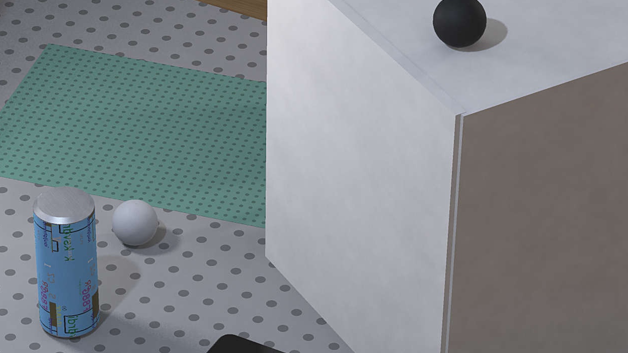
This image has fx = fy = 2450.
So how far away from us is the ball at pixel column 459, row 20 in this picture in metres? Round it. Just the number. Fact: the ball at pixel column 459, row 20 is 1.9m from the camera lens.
1.9

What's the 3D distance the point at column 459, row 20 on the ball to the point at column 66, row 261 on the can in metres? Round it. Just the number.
0.4

